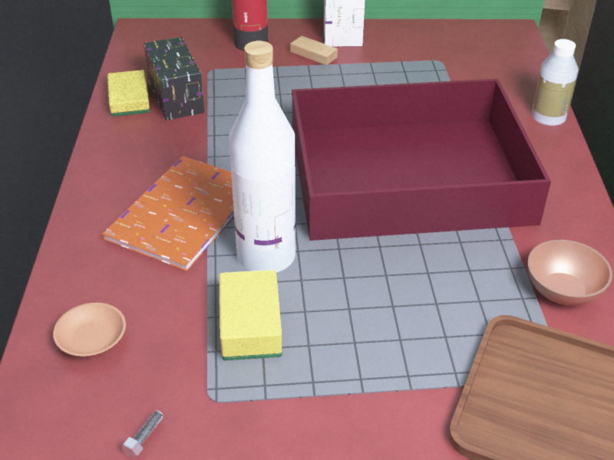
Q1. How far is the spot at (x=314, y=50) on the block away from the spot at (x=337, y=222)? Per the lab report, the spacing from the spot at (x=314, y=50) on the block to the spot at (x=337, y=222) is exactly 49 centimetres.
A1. The distance from the spot at (x=314, y=50) on the block to the spot at (x=337, y=222) is 49 centimetres.

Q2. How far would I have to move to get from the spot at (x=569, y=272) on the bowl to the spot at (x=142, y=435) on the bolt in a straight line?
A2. As the crow flies, the spot at (x=569, y=272) on the bowl to the spot at (x=142, y=435) on the bolt is 59.3 centimetres.

